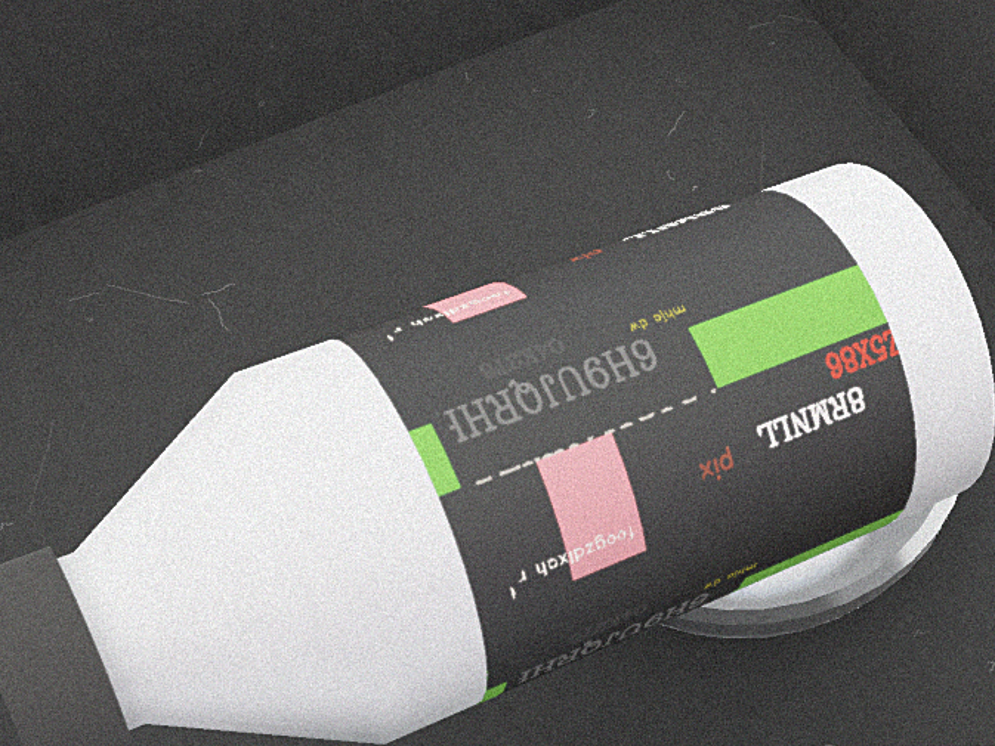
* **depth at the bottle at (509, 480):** 26.2 cm
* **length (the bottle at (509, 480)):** 14.8 cm
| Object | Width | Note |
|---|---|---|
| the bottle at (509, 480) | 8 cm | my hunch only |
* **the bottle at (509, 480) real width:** 5.6 cm
